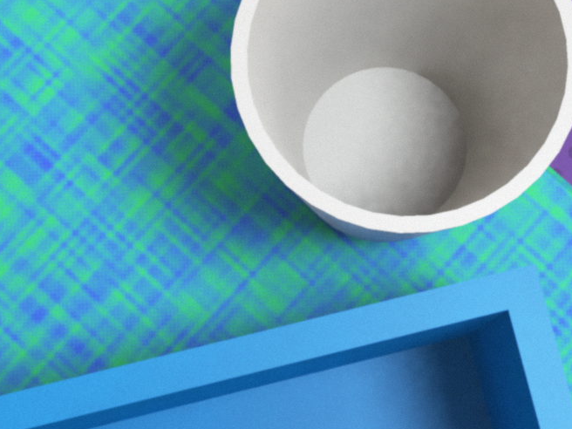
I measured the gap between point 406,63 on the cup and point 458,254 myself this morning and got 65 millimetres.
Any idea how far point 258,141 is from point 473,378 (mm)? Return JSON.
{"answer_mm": 141}
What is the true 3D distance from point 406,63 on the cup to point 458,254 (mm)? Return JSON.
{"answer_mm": 65}
